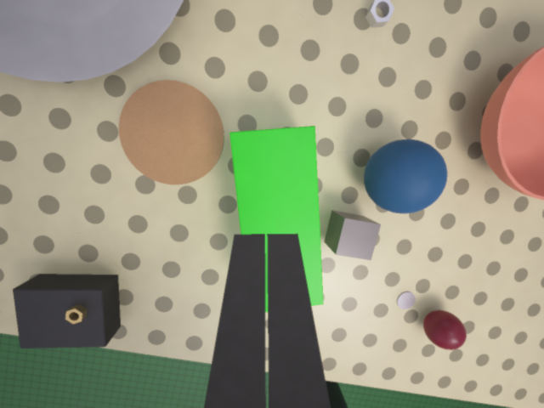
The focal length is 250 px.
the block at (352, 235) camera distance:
9 in
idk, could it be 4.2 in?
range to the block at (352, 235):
9 in
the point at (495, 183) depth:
10.8 in
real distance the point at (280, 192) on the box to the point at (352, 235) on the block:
3.3 in
